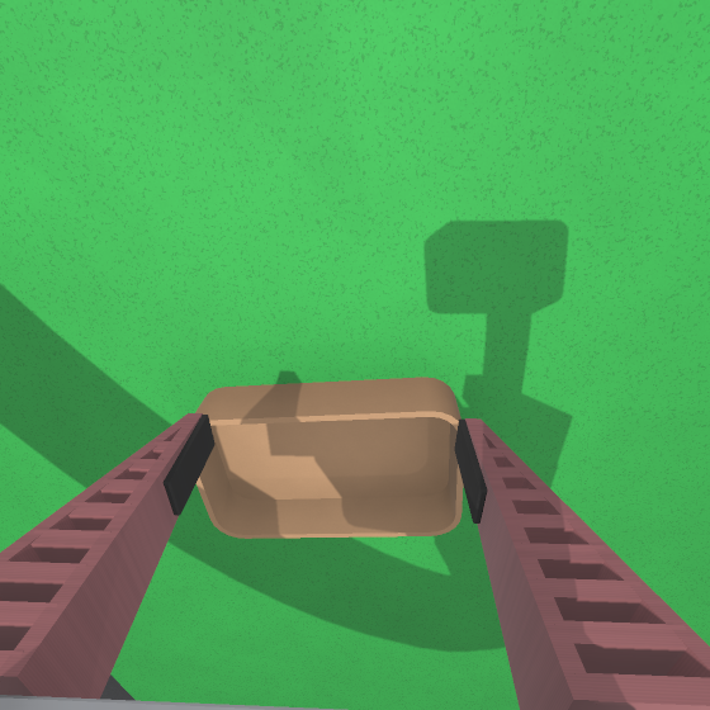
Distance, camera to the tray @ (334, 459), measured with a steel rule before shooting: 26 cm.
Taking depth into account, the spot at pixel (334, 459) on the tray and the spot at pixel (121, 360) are 14.1 cm apart.
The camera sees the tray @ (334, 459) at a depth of 26 cm.
